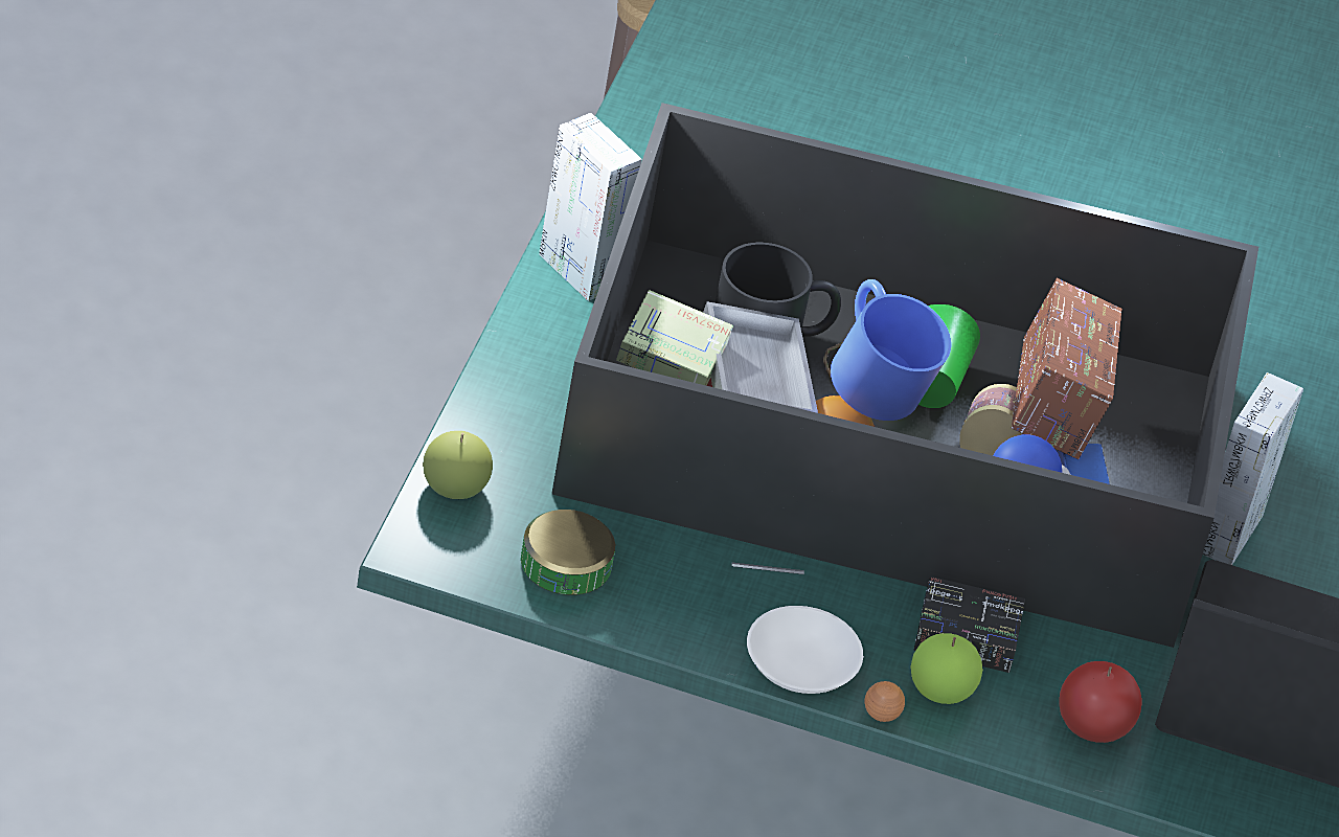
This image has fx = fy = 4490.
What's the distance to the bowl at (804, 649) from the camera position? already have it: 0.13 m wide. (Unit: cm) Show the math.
Physical size = 13.0 cm, as given
Edges: (748, 649), (862, 649)
Apparent size = 862 - 748 = 114 px
Depth = focal length * physical size / apparent size = 4490 * 13.0 / 114 = 512.0 cm
